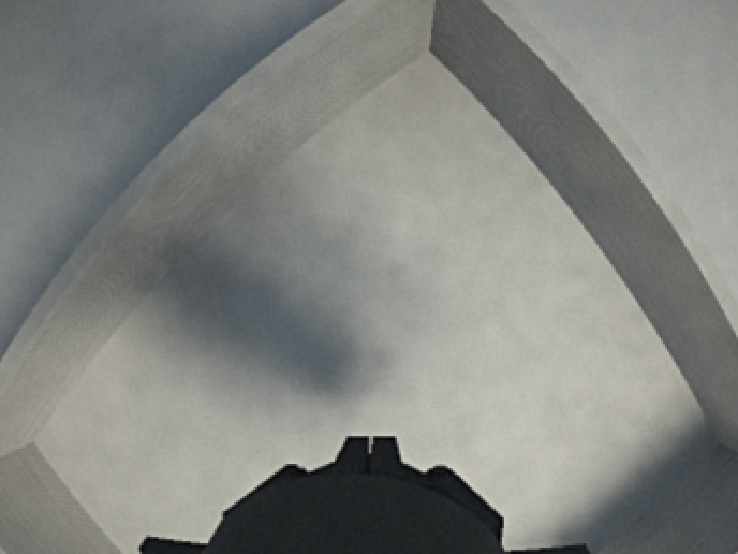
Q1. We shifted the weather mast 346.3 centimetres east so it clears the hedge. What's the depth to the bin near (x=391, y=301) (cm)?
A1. 18.4 centimetres

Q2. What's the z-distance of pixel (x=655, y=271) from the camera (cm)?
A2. 14.6 centimetres

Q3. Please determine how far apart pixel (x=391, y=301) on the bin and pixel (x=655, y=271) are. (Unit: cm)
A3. 10.2 centimetres

